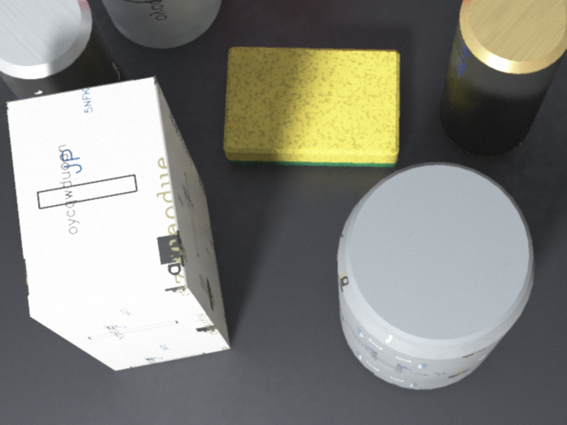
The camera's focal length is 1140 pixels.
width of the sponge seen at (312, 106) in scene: 6.5 cm
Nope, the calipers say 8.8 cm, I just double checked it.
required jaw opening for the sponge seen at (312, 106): 8.8 cm
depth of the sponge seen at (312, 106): 85.2 cm
